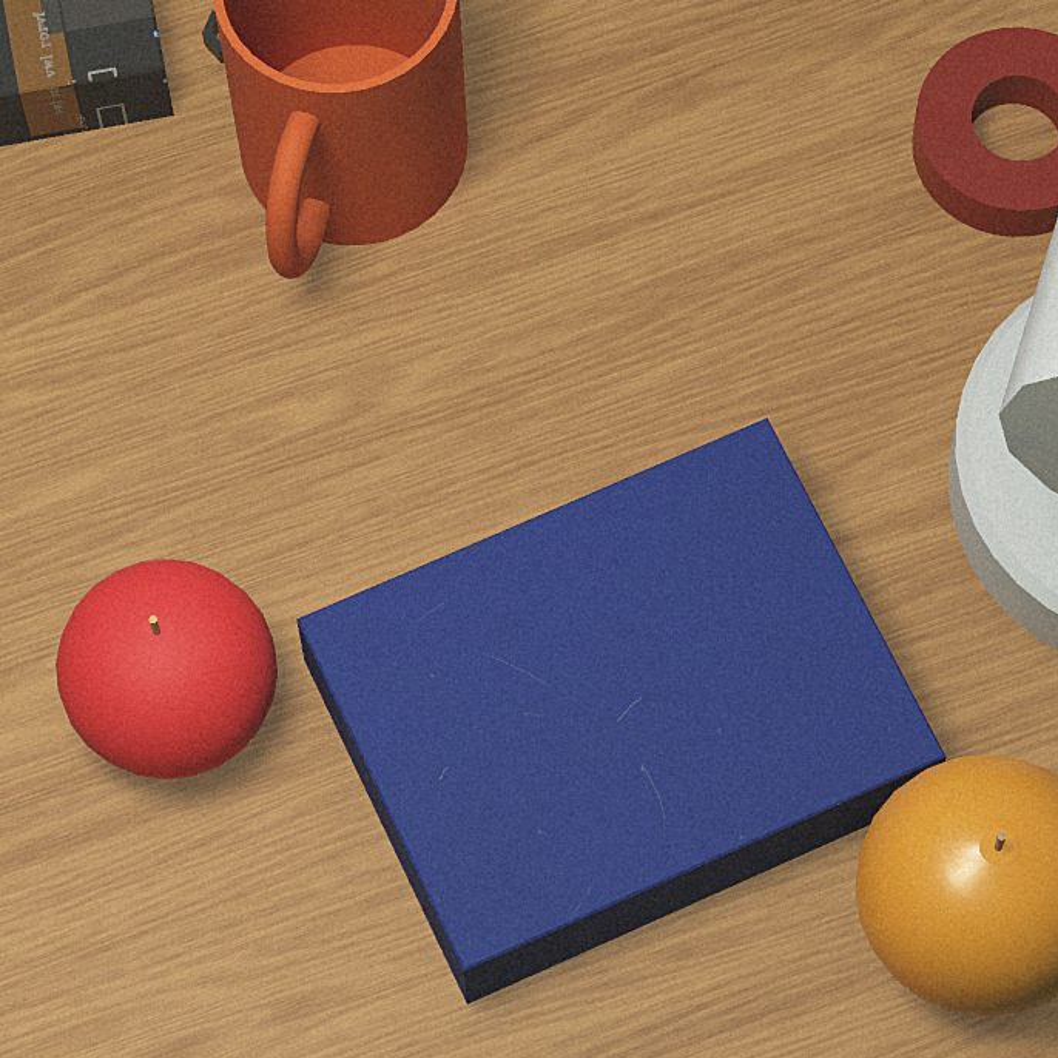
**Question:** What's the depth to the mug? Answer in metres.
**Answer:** 1.23 m.

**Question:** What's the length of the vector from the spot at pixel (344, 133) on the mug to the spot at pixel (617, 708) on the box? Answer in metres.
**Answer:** 0.2 m.

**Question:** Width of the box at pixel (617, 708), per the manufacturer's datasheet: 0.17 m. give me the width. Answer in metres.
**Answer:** 0.17 m.

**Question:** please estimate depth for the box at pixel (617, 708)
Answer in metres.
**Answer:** 1.25 m.

